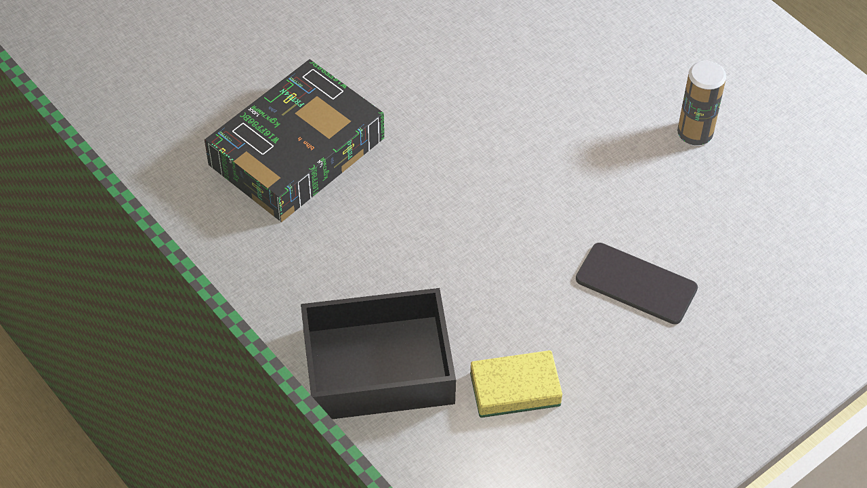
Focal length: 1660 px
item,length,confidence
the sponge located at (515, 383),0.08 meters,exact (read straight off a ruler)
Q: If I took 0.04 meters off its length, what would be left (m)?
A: 0.04
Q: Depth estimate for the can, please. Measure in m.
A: 1.69
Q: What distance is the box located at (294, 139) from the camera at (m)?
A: 1.7
